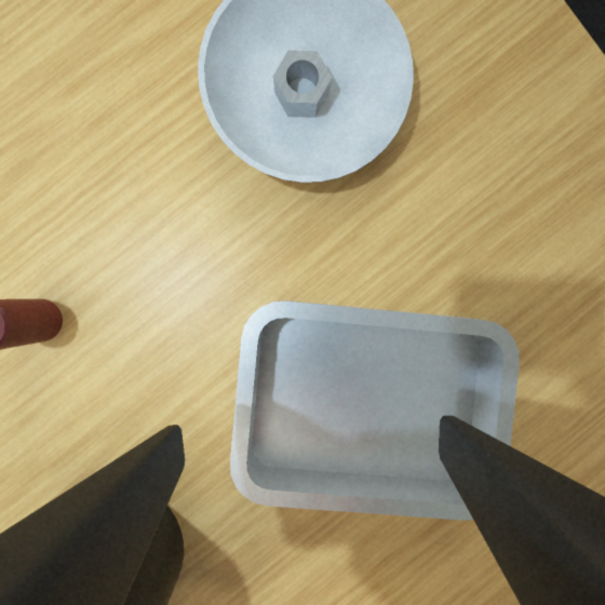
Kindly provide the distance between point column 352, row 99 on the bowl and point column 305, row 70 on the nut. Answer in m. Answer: 0.029 m.
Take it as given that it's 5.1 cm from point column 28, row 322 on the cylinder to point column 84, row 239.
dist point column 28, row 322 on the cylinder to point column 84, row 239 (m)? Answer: 0.051 m.
